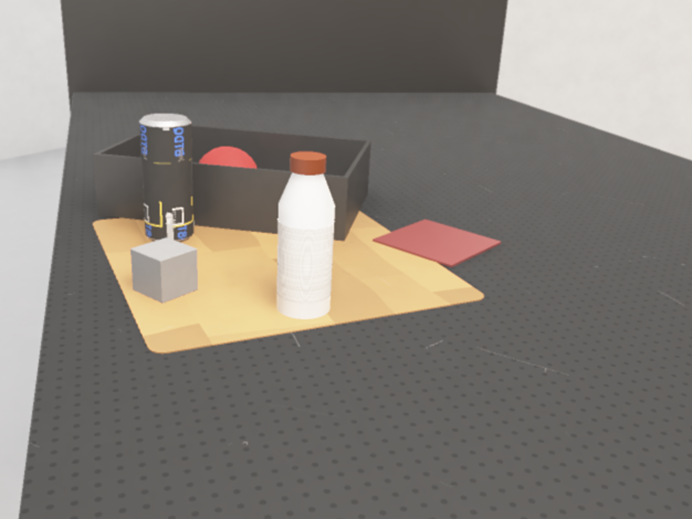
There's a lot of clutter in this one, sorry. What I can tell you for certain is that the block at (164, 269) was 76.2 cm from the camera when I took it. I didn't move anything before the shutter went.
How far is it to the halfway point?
It works out to 38.1 cm.
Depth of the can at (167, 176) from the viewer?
Depth: 90.1 cm.
